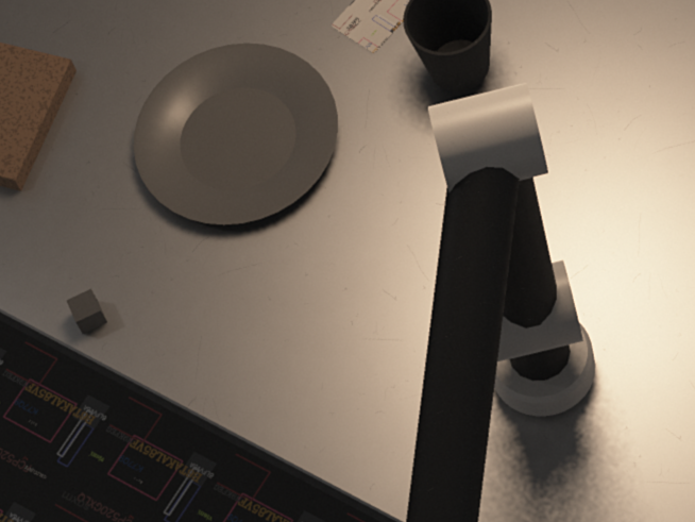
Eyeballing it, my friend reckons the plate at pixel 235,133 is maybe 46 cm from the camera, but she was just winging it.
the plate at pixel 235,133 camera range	251 cm
